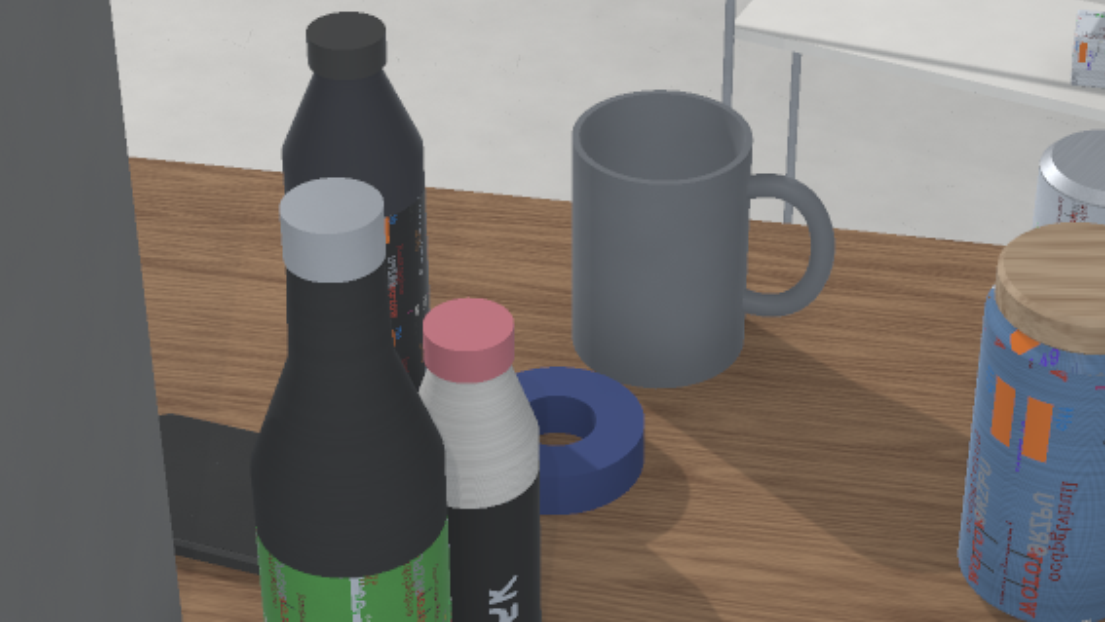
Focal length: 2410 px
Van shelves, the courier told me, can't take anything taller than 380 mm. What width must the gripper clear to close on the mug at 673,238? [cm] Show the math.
Depth ≈ 98.9 cm
Endpoints: (571, 238), (833, 238)
Span in the image = 833 - 571 = 262 px
Actual span = depth * span in the image / focal length = 98.9 * 262 / 2410 = 10.8 cm
